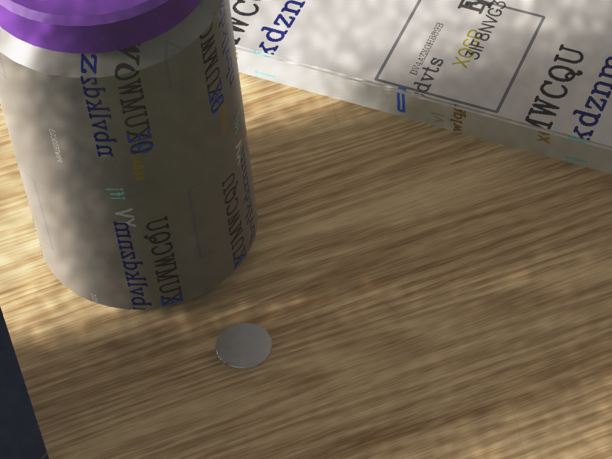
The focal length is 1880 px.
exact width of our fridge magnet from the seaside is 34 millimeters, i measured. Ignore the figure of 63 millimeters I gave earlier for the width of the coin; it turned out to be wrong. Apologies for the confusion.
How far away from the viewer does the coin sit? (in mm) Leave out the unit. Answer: 644
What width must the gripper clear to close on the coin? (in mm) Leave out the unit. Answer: 19
